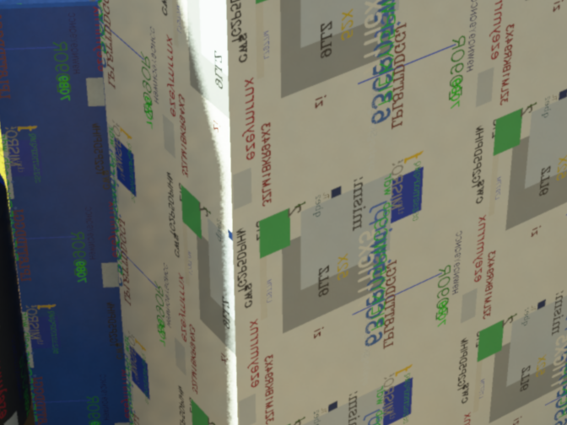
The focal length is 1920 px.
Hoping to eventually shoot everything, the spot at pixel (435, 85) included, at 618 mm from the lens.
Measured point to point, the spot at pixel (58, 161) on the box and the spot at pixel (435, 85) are 117 mm apart.
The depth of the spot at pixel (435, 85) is 484 mm.
